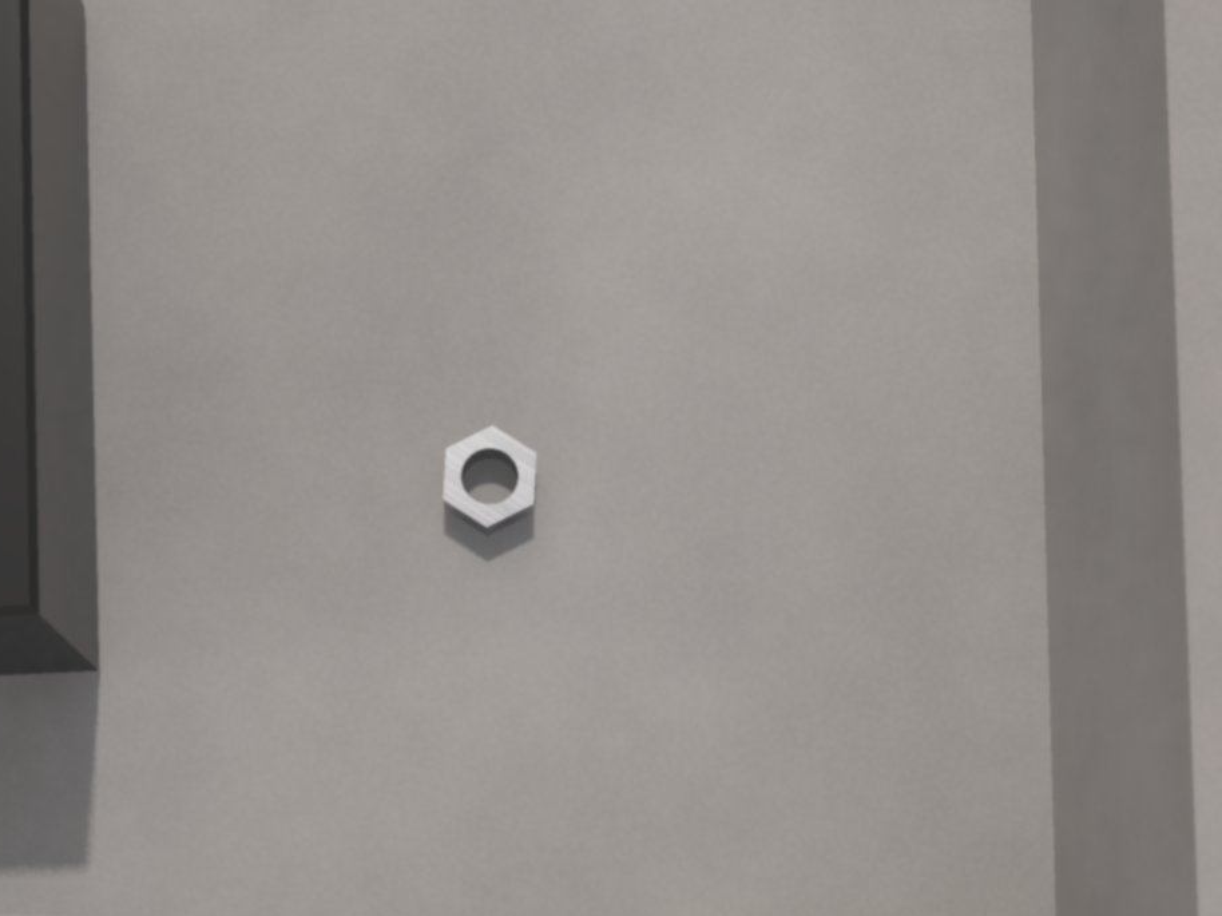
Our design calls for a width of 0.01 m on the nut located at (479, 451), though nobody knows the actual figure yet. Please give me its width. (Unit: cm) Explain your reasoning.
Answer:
Distance ≈ 35.9 cm
Edge pixels: (444, 478), (533, 483)
Apparent span = √((533 − 444)² + (483 − 478)²) = 89 px
Focal length ≈ 2530 px
Actual span = distance × apparent span ÷ focal length = 35.9 × 89 ÷ 2530 = 1.3 cm
